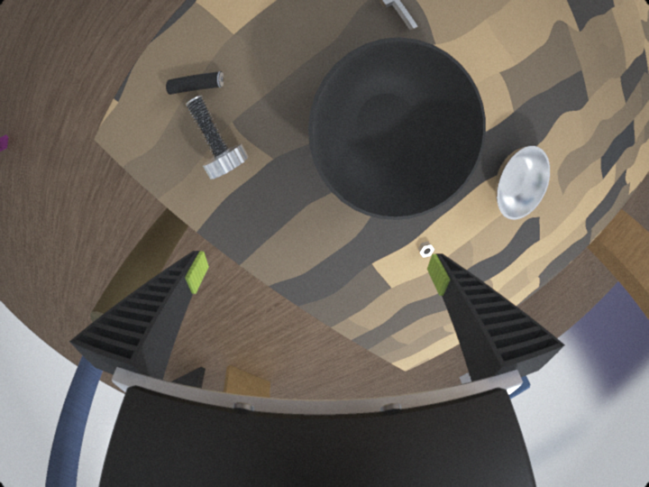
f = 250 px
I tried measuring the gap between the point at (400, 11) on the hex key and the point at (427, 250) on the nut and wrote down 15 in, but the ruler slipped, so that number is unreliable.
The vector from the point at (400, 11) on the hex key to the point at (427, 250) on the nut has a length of 10.3 in.
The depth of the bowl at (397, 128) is 8 in.
